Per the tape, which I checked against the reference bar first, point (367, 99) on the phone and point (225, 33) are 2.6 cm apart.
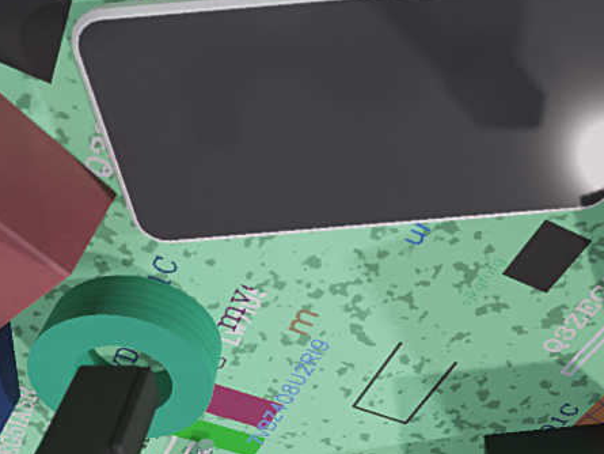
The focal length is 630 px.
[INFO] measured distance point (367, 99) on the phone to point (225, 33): 2.6 cm
